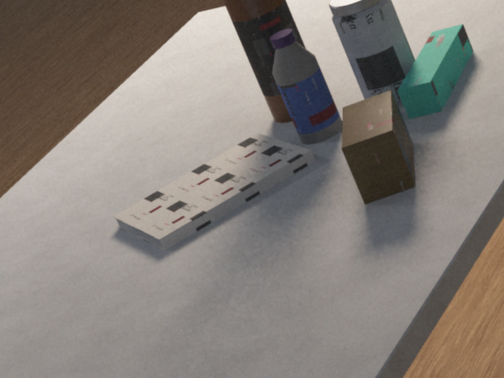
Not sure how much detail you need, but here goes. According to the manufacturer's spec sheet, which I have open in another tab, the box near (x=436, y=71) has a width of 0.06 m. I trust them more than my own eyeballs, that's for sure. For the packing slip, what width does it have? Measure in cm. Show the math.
True span = 6.0 cm, as given
There's nothing to calculate: the width is 6.0 cm.
